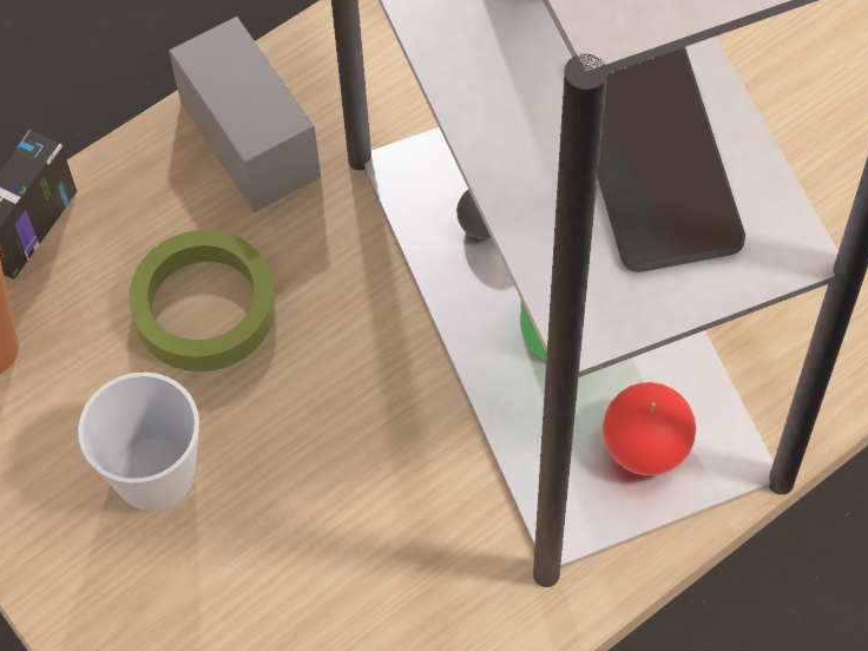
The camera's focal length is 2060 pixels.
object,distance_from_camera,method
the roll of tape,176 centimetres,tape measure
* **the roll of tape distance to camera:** 176 centimetres
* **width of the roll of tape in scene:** 12 centimetres
